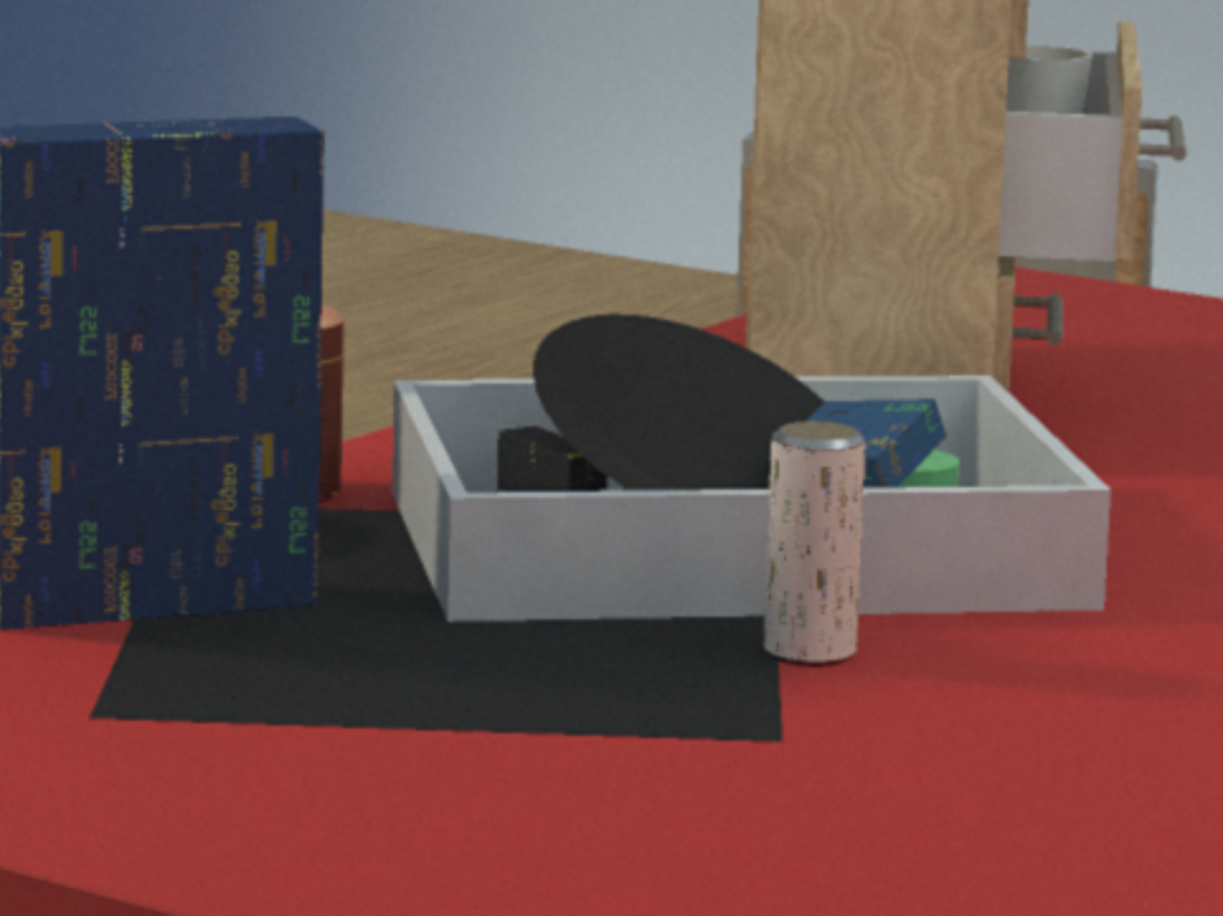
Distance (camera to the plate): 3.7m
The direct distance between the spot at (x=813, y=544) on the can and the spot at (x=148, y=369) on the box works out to 0.53m.
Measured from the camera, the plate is 3.7m away.
